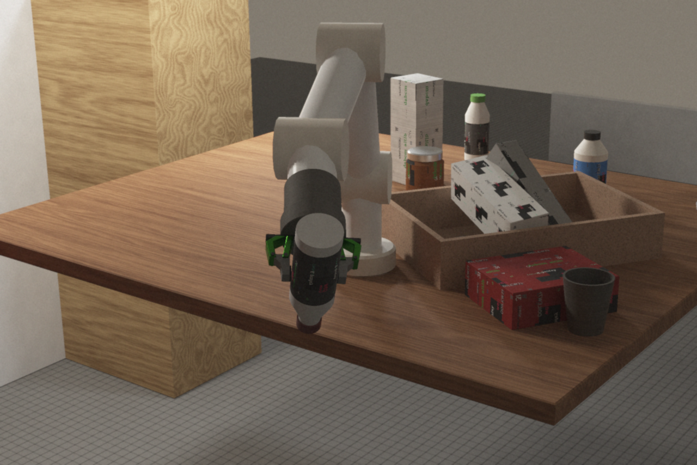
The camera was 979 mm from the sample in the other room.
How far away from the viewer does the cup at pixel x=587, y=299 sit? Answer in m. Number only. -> 1.5
